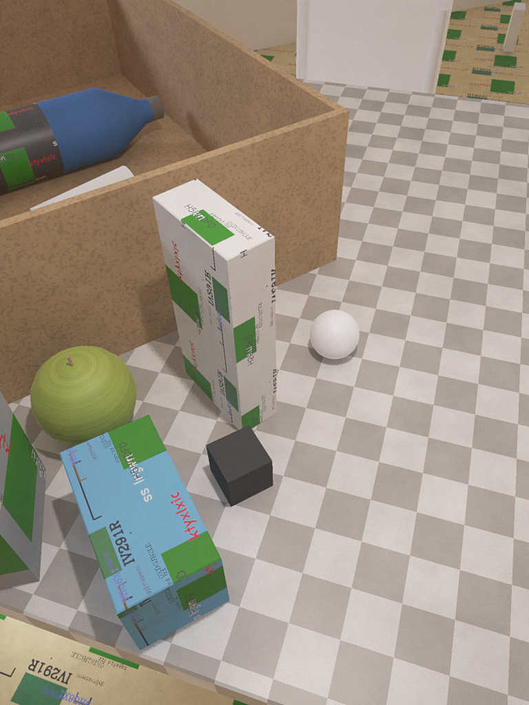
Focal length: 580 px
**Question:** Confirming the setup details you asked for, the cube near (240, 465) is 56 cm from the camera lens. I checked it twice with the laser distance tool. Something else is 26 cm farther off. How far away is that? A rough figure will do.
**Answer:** 82 cm

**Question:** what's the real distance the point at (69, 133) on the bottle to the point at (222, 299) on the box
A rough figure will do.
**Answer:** 60 cm

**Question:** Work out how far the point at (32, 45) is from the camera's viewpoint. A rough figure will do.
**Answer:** 114 cm

